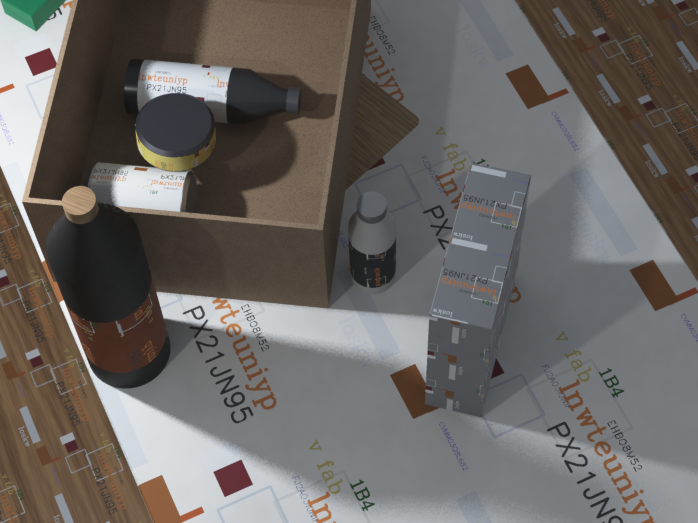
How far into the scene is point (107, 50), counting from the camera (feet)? 6.1 feet
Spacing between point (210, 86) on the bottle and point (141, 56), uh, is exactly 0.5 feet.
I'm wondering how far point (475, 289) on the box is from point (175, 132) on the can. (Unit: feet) 1.5 feet
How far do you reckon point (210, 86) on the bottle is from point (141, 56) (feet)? 0.5 feet
